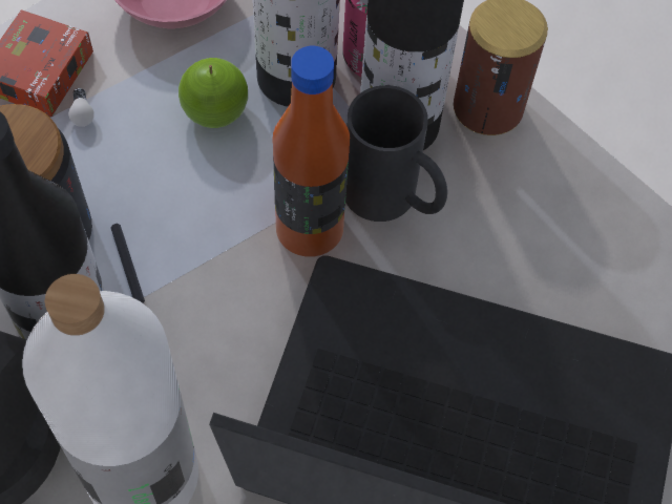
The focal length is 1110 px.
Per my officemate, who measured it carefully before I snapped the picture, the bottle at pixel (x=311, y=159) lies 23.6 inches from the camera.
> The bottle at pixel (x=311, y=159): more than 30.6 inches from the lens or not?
no
